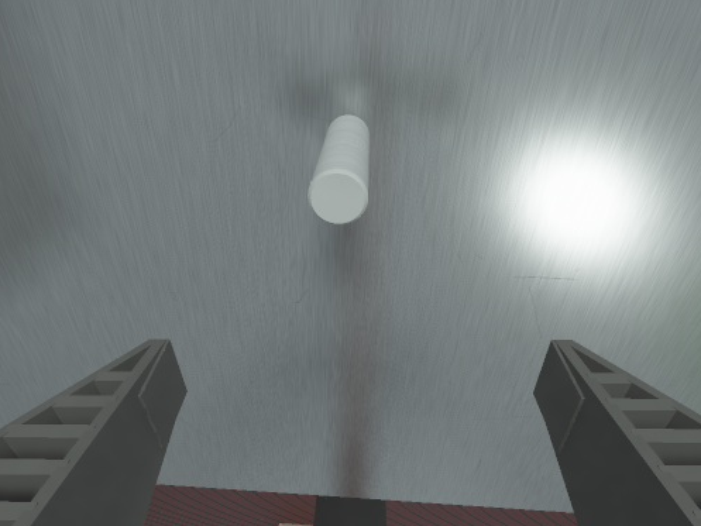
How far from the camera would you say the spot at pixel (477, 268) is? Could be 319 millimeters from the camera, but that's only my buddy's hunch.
roughly 244 millimeters

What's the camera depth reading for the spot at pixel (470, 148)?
roughly 208 millimeters

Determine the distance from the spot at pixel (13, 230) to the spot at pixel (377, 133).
roughly 213 millimeters

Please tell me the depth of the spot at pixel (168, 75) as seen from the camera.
roughly 196 millimeters

